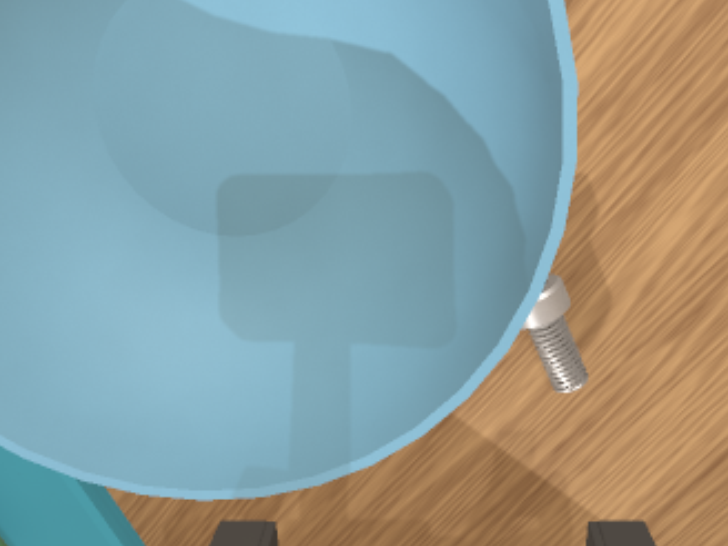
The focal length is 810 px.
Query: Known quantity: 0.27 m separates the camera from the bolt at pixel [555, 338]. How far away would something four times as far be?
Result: 1.08 m
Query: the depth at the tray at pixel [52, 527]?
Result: 0.33 m
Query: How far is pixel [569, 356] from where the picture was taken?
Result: 0.273 m
